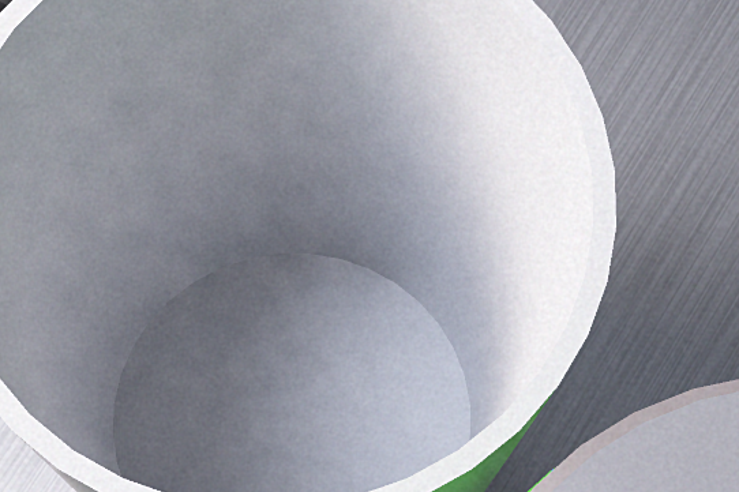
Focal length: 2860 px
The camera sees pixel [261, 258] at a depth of 18.5 inches.
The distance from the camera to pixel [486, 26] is 15.5 inches.
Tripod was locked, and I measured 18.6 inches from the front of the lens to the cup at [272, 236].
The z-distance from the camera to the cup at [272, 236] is 18.6 inches.
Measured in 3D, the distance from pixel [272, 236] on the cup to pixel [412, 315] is 1 inch.
